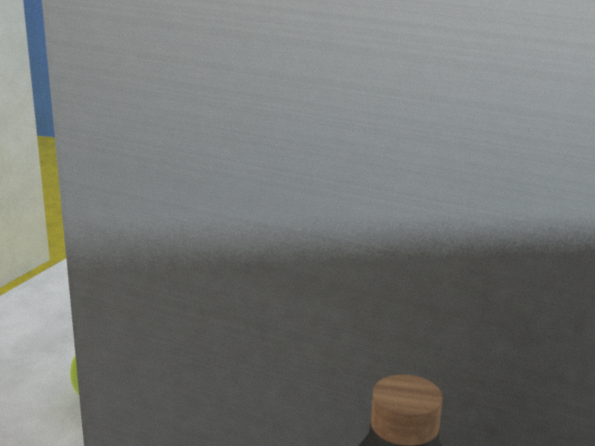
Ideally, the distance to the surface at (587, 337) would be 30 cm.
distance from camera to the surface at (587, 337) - 47.4 cm
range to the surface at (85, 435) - 67 cm
